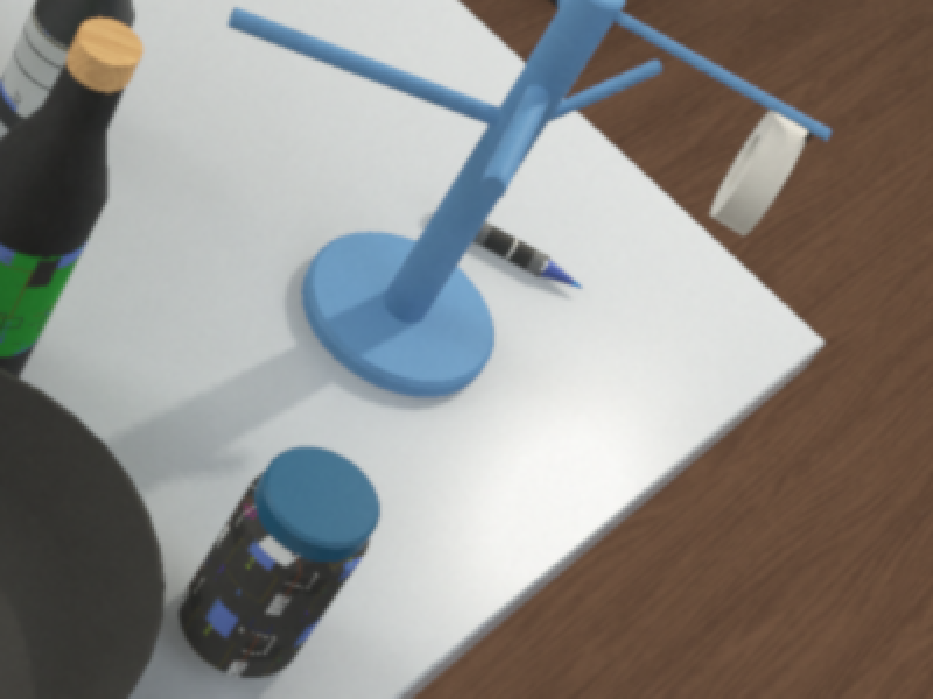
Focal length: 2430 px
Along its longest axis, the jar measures 12.2 centimetres.
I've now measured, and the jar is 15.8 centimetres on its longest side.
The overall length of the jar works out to 15.8 centimetres.
